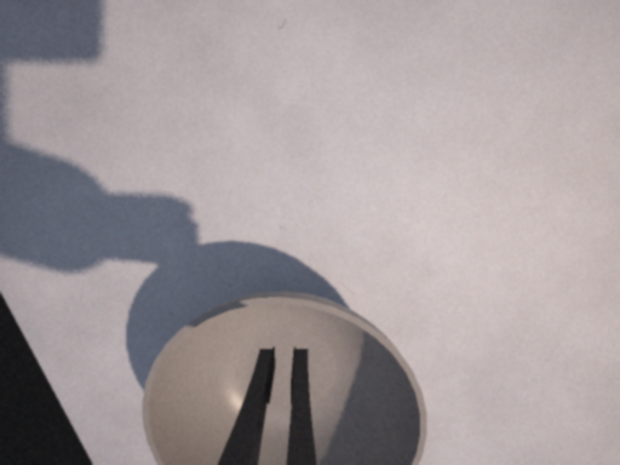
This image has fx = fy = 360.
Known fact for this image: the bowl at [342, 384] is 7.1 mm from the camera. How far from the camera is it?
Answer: I think there's been a mix-up: it looks like 214 mm, not 7.1 mm.
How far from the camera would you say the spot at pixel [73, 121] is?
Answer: approx. 188 mm
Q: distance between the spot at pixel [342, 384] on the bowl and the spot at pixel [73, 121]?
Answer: approx. 205 mm
